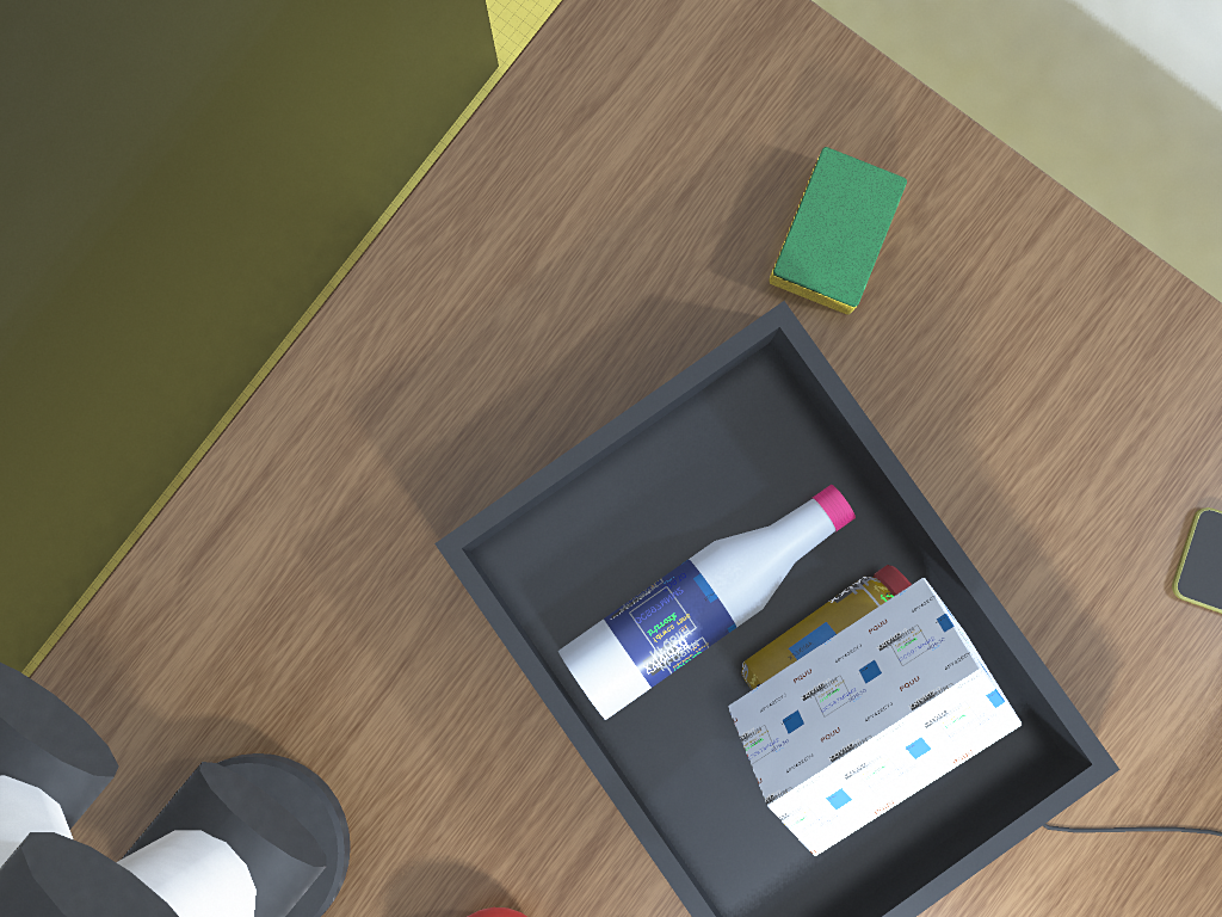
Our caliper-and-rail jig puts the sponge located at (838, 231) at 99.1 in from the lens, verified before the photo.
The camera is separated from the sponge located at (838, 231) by 99.1 in.
